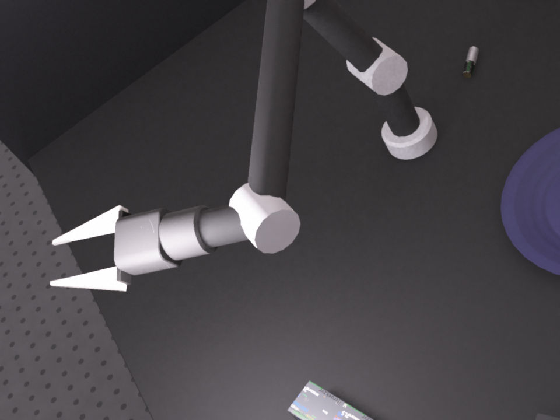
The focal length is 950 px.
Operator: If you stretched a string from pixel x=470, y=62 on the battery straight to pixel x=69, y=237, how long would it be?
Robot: The distance is about 24.8 in.
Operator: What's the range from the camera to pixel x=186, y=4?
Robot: Roughly 66 in from the viewpoint.
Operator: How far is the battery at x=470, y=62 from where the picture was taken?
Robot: Somewhere near 54.4 in.
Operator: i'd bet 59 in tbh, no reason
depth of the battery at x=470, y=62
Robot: Estimated at 54.4 in.
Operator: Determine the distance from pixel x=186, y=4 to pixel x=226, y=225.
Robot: They're about 30 in apart.
